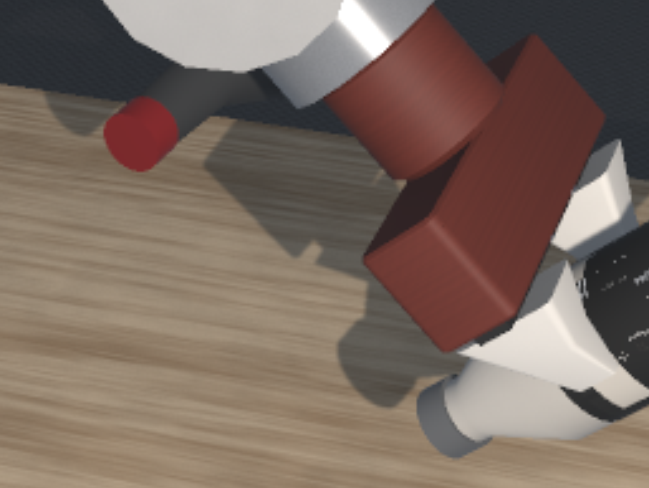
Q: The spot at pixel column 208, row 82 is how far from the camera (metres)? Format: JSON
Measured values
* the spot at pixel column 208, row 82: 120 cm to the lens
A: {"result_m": 1.2}
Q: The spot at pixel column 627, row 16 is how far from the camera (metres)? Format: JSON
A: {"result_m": 4.68}
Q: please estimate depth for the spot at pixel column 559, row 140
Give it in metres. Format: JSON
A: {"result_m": 0.958}
